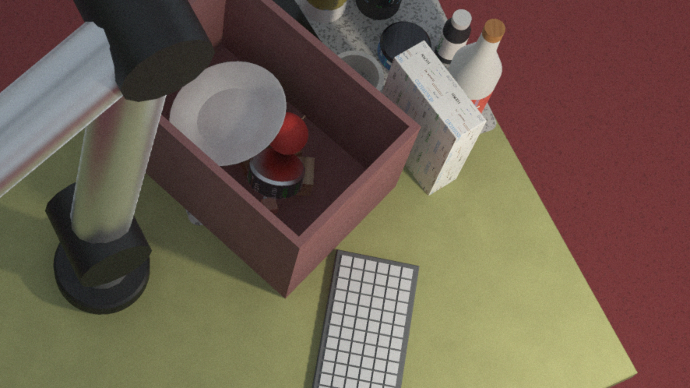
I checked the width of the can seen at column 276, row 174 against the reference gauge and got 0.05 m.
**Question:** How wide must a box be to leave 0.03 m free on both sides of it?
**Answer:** 0.11 m

